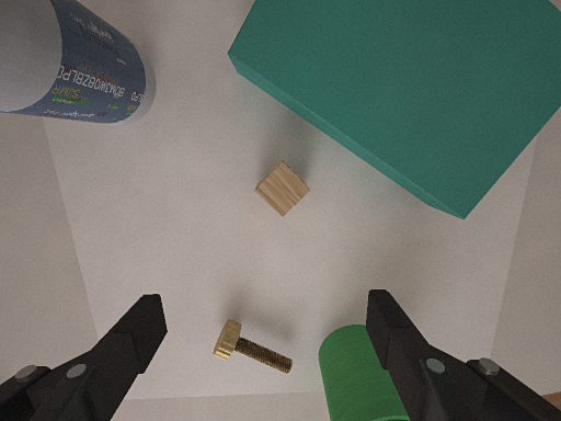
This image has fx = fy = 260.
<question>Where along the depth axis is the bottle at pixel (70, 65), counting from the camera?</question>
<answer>Roughly 105 mm</answer>
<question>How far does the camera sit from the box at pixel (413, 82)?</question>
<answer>Roughly 142 mm</answer>
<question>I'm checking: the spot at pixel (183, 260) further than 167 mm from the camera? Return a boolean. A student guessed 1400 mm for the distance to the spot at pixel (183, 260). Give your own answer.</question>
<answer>True</answer>
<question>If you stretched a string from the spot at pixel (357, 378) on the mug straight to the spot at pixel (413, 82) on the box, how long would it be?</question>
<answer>Roughly 194 mm</answer>
